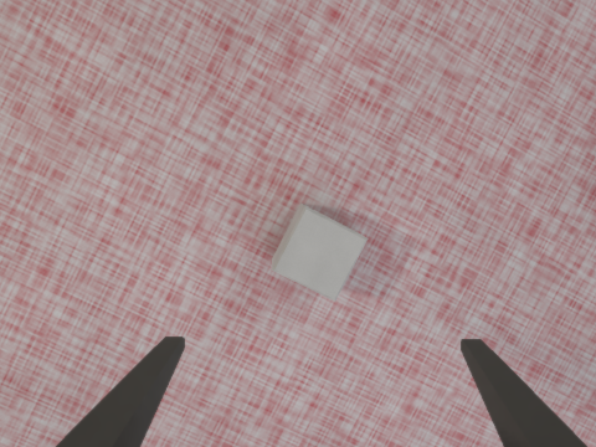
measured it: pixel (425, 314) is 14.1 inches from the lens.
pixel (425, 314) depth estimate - 14.1 inches
